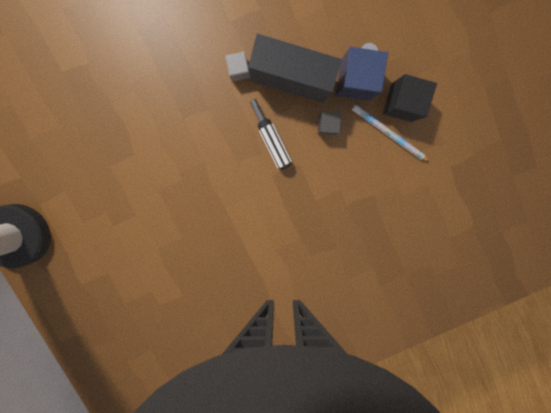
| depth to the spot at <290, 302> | 45.3 centimeters |
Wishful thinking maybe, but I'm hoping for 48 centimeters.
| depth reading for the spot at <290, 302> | 45.3 centimeters |
